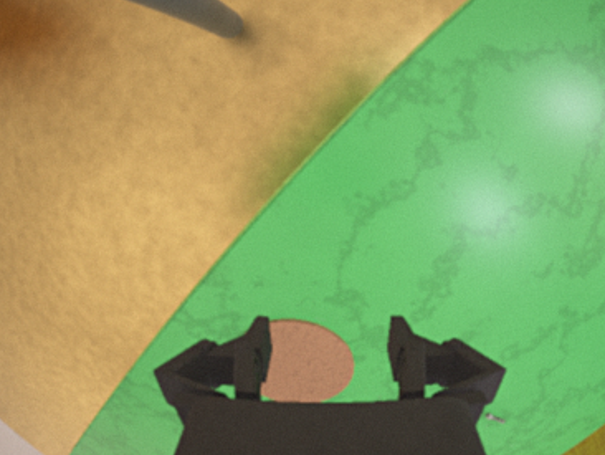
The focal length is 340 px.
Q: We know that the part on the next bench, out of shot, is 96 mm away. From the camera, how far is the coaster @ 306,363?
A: Approximately 268 mm.
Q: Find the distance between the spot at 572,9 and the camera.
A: 144 mm from the camera.
